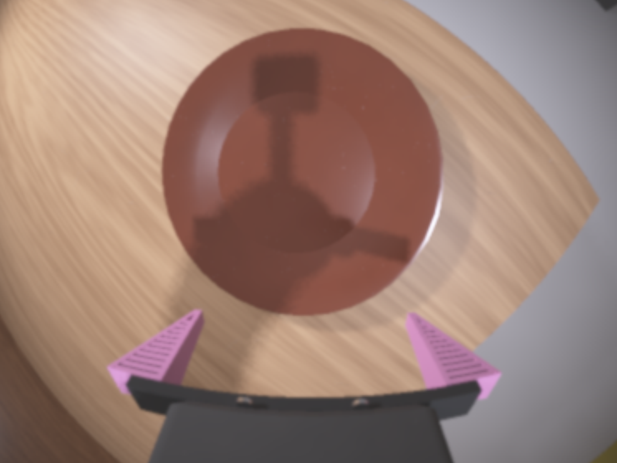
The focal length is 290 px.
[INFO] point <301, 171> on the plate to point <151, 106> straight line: 16.7 centimetres
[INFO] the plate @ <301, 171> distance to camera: 21.2 centimetres
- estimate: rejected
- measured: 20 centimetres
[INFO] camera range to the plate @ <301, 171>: 20 centimetres
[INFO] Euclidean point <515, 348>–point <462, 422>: 49.7 centimetres
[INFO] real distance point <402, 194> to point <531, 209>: 10.9 centimetres
